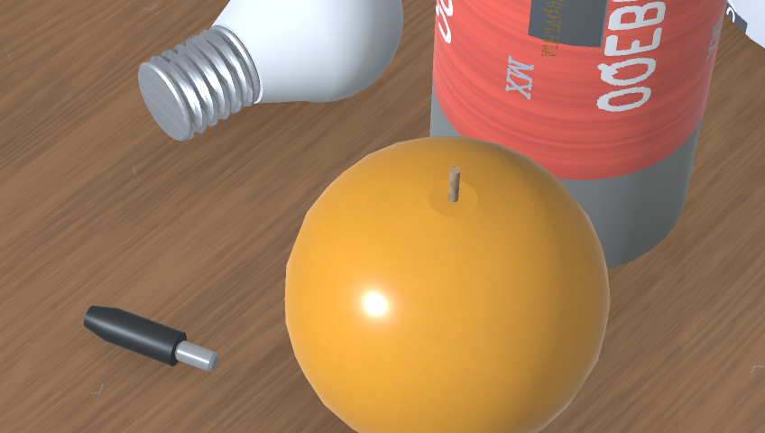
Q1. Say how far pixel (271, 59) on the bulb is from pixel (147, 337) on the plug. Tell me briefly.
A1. approx 8.9 centimetres

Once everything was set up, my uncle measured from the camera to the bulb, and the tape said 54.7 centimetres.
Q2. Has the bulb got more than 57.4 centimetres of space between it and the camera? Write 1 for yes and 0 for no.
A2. 0

